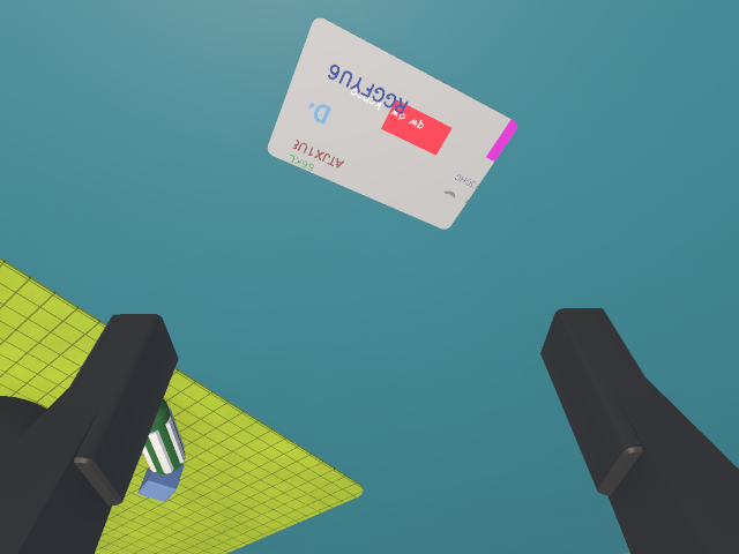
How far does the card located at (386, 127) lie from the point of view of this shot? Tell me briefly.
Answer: 17.7 centimetres, roughly.
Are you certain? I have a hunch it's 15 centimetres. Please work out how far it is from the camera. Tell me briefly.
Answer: Looks like 17.7 centimetres.
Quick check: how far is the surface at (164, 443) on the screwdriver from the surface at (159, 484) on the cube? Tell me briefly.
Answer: They're about 4.9 centimetres apart.
